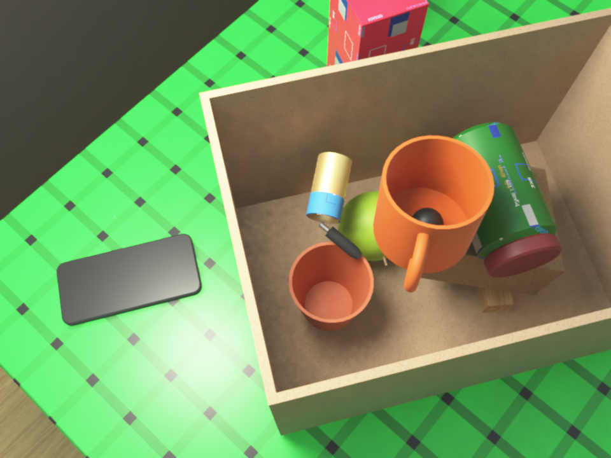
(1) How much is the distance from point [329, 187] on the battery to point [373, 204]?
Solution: It's about 7.2 centimeters.
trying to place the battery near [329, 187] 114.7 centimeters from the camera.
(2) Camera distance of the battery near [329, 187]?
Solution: The camera is 59.1 centimeters from the battery near [329, 187].
